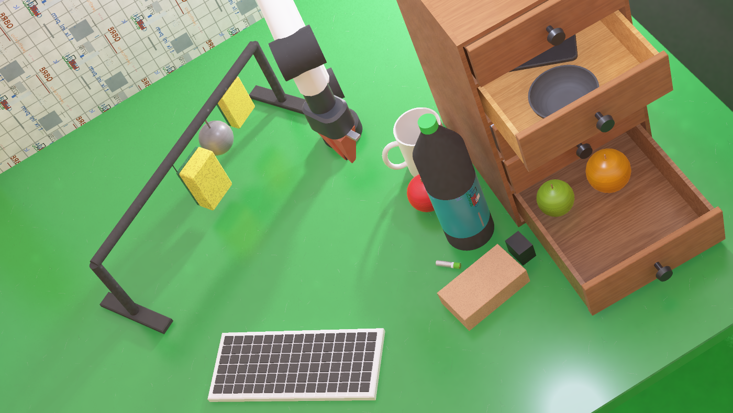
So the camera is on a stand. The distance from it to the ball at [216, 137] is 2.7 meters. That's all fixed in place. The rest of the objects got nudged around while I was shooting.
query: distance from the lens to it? 2.7 meters.
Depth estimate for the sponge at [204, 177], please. 2.66 meters.
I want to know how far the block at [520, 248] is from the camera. 2.44 meters.
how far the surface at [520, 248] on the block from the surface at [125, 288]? 0.89 meters.
